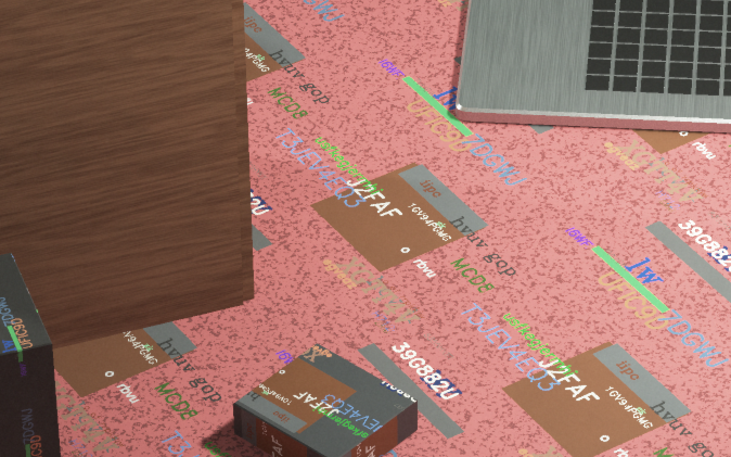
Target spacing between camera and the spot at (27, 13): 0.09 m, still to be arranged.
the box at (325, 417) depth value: 2.78 m
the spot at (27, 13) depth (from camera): 2.71 m
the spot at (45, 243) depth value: 2.83 m
